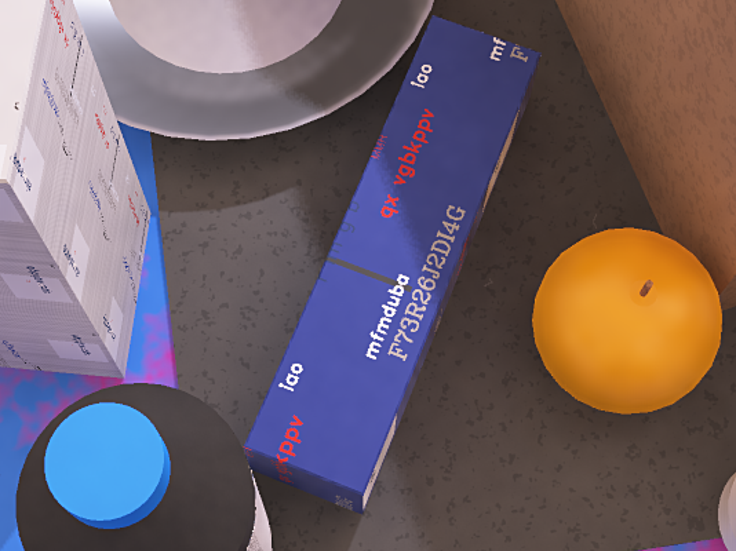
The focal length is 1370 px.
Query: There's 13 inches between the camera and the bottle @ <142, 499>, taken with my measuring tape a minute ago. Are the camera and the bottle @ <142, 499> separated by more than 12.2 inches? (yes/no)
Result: Yes.
